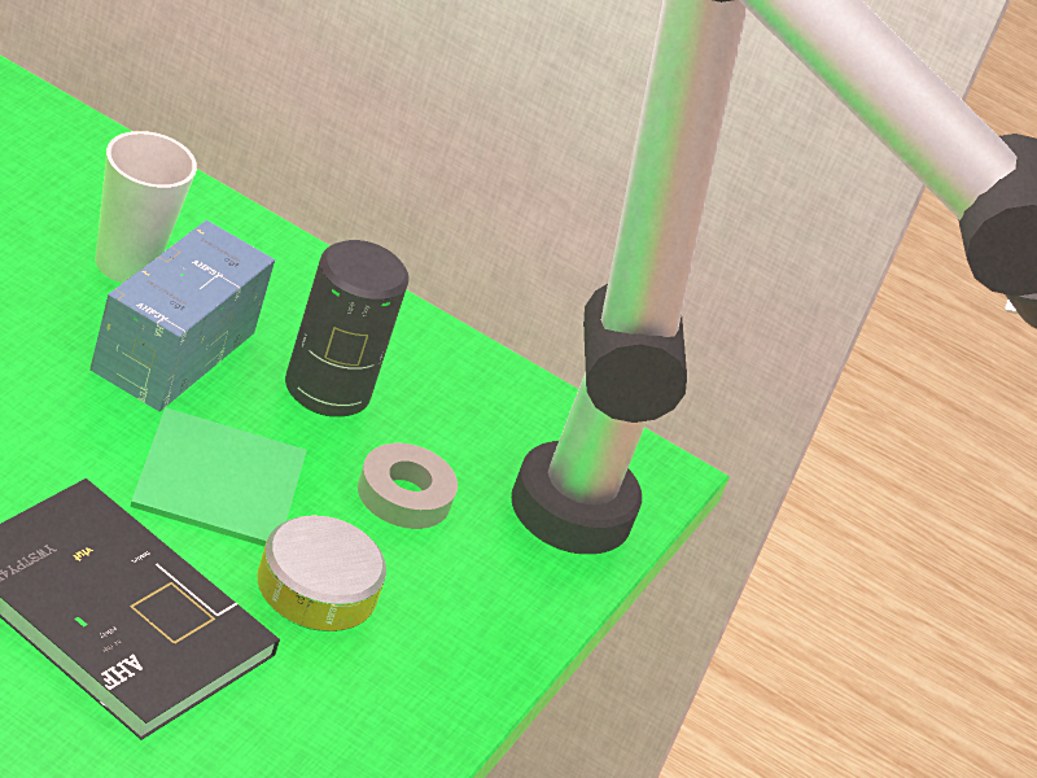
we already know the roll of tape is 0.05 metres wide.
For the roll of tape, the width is 0.05 metres.
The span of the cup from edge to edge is 0.04 metres.
